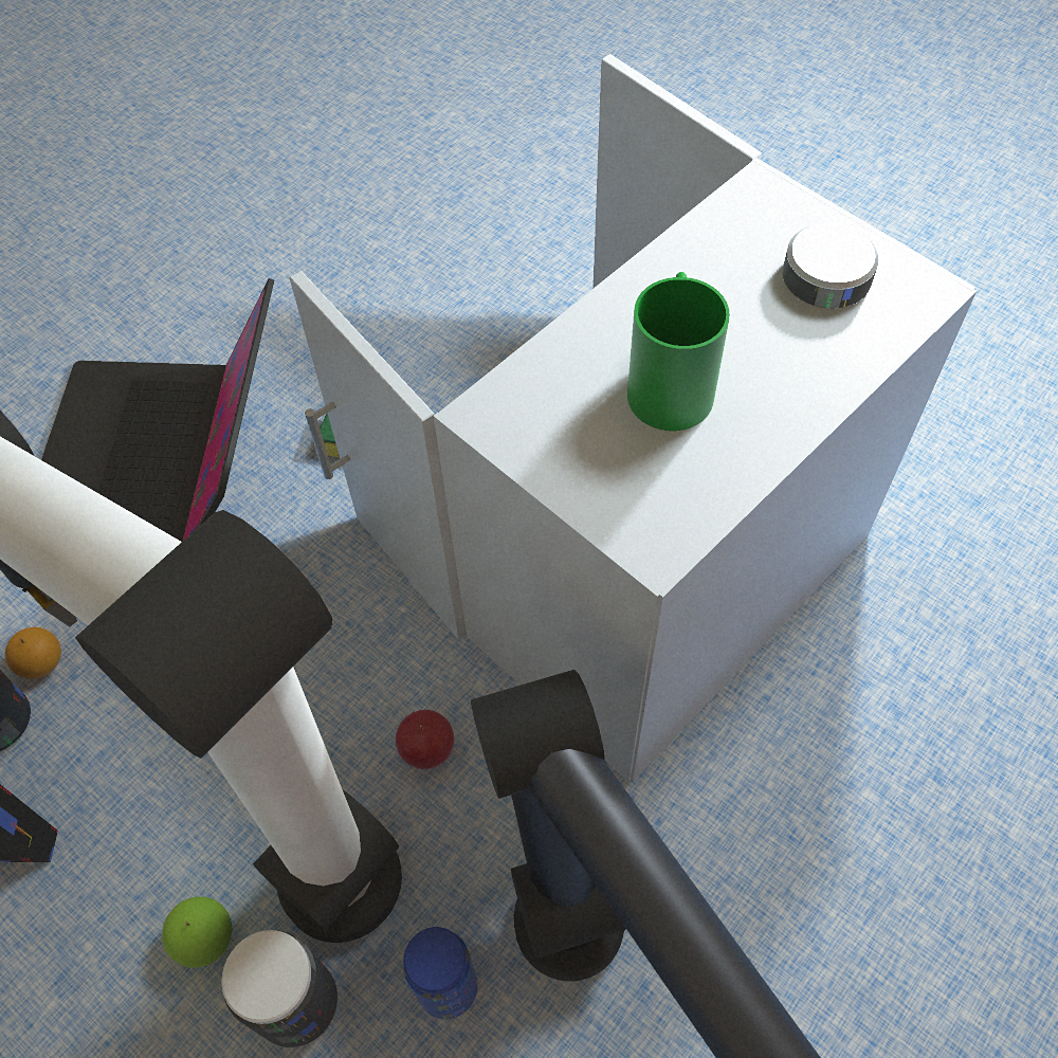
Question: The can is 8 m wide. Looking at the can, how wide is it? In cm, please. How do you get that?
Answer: 8 m can't be right, so I'll go by the picture.
Distance ≈ 107.1 cm
Edges: (787, 251), (873, 280)
Size in pixels = √((873 − 787)² + (280 − 251)²) = 91 px
Focal length ≈ 1150 px
True size = distance × size in pixels / focal length = 107.1 × 91 / 1150 = 8.5 cm
